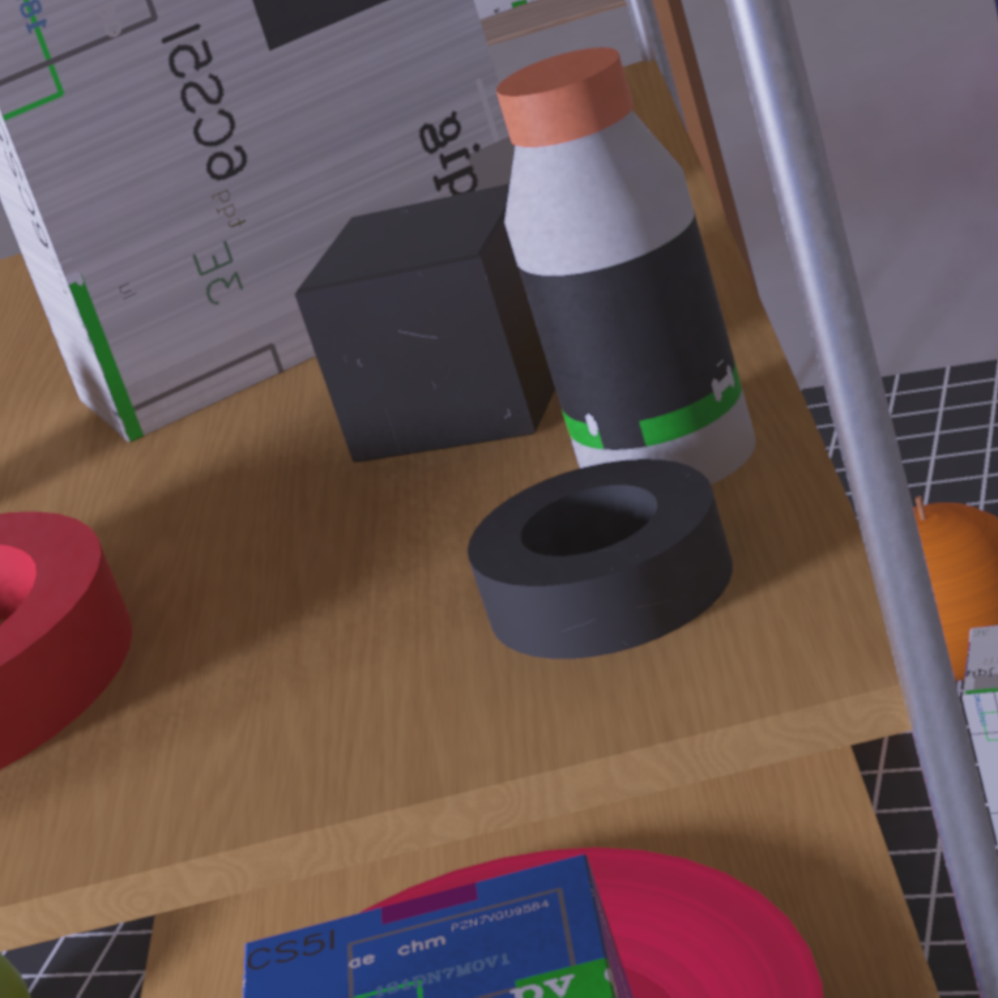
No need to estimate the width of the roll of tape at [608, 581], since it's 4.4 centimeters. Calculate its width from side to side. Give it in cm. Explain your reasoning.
Actual size ~ 4.4 cm (from the question)
Answer: 4.4 cm
